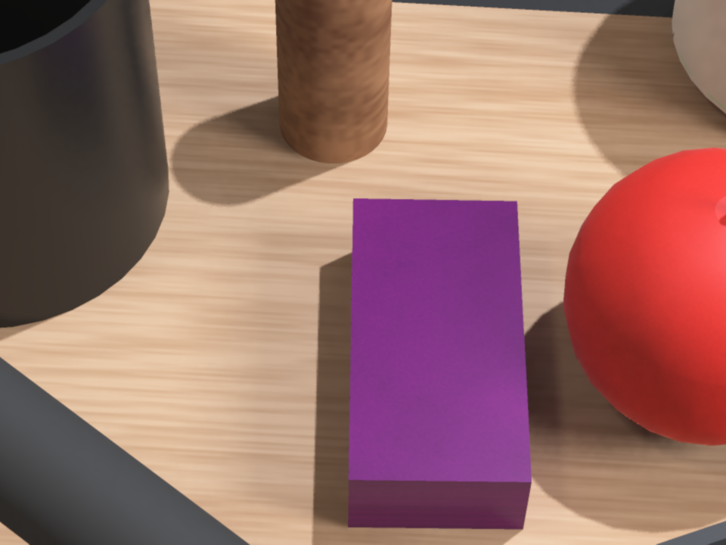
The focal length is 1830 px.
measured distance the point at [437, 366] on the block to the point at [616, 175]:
10 centimeters.
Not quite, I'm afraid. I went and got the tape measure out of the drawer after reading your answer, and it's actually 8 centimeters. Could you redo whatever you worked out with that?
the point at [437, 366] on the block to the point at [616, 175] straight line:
8 centimeters.
